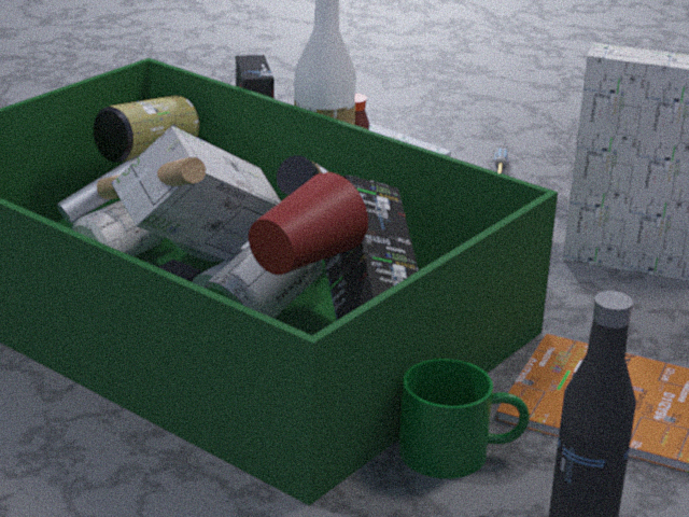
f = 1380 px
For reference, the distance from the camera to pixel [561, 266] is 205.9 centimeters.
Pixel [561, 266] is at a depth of 205.9 centimeters.
